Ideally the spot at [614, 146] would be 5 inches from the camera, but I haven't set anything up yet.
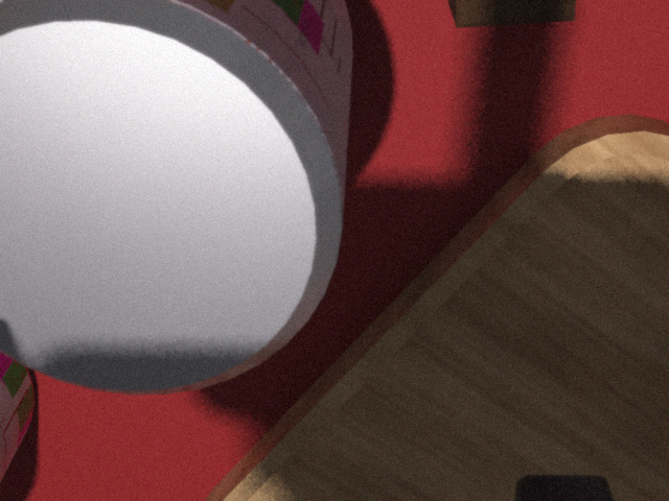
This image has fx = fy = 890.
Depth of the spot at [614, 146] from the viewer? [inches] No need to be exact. 9 inches
